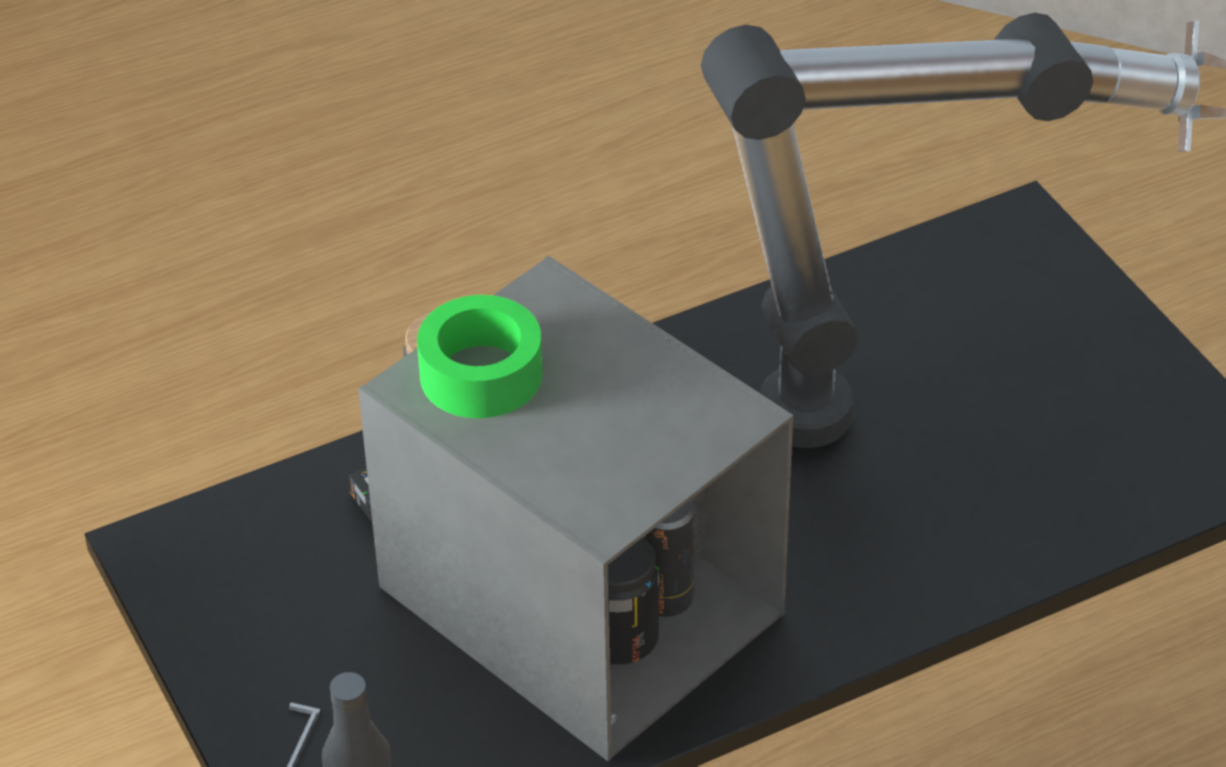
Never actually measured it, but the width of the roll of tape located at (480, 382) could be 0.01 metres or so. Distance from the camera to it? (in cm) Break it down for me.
True size ~ 11.1 cm
Endpoints: (419, 356), (541, 356)
Size in the image = 541 - 419 = 122 px
Focal length ~ 2890 px
Depth = focal length * true size / size in the image = 2890 * 11.1 / 122 = 262.9 cm
